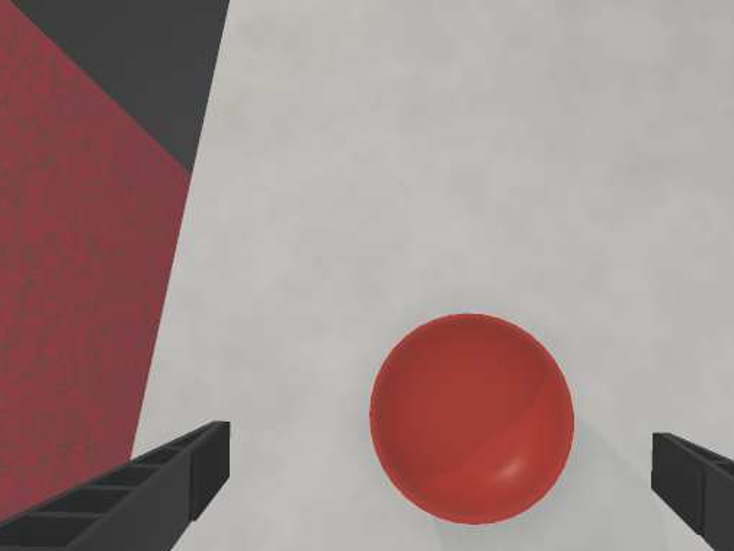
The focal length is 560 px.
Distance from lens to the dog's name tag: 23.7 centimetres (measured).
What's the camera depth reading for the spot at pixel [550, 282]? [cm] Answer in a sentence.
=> The camera is separated from the spot at pixel [550, 282] by 42.1 centimeters.
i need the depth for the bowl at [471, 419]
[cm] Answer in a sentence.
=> The camera is separated from the bowl at [471, 419] by 40 centimeters.
